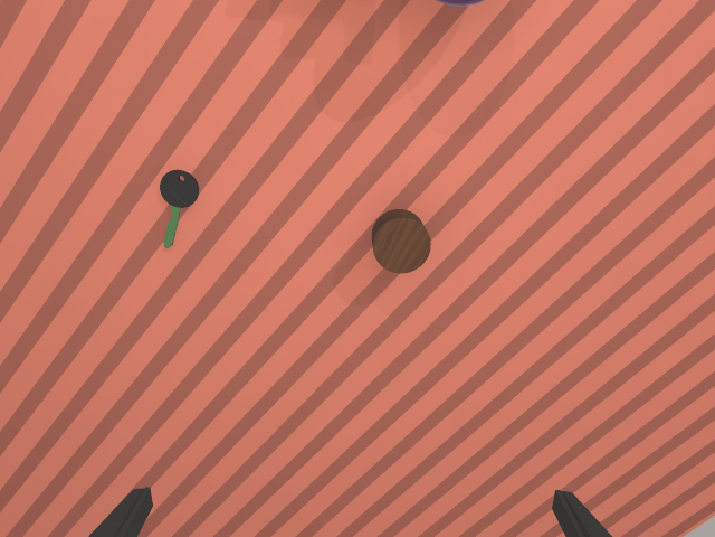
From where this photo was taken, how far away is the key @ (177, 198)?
31.7 centimeters

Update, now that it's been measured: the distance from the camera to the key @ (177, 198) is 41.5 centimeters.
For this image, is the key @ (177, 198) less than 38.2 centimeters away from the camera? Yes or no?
No

